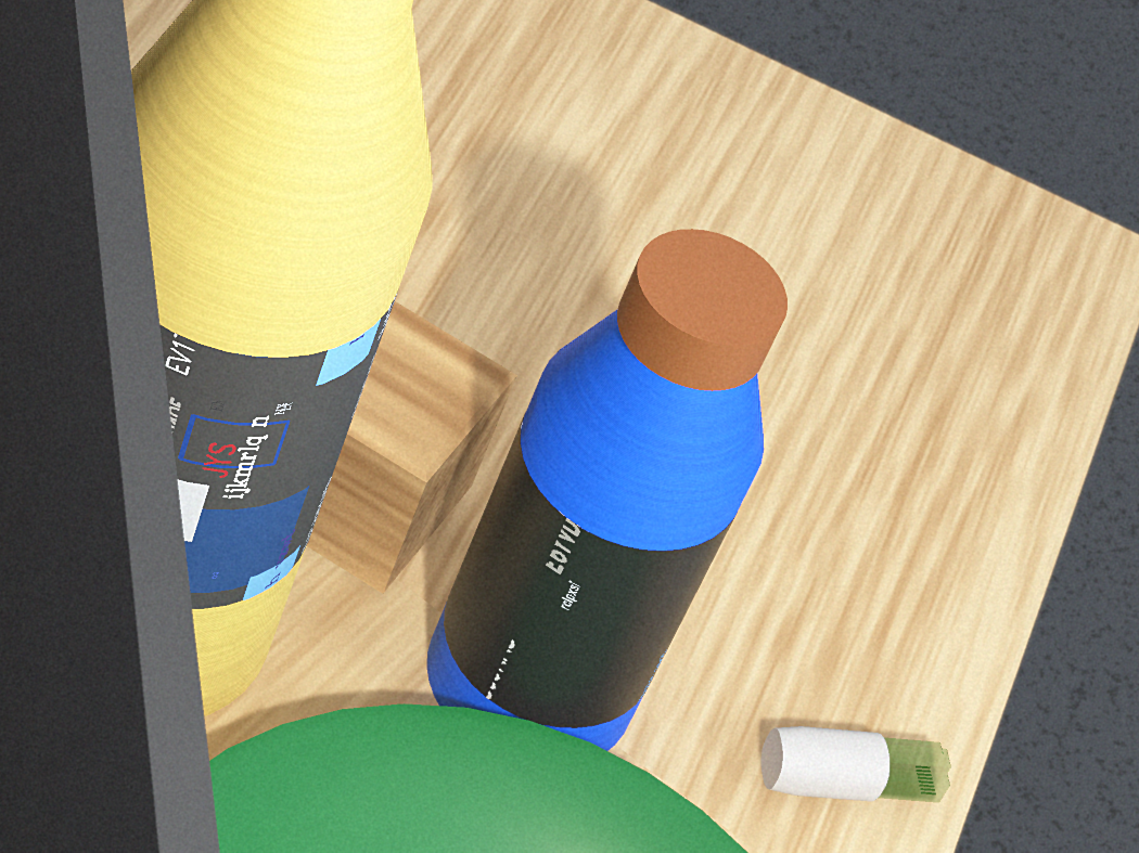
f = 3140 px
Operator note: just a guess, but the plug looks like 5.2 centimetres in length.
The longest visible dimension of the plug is 4.1 centimetres.
